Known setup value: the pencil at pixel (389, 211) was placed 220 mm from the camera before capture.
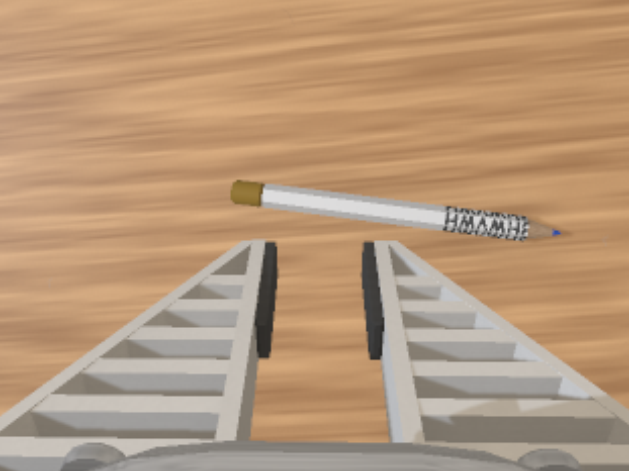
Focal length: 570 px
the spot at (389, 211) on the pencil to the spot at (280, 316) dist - 61 mm
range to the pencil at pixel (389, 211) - 220 mm
